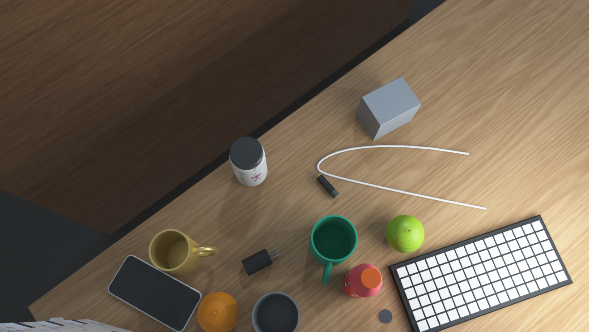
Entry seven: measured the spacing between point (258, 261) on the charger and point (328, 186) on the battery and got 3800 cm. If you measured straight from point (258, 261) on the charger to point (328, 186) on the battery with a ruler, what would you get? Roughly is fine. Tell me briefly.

It looks closer to 19 cm, so I'd double-check that 3800 cm.

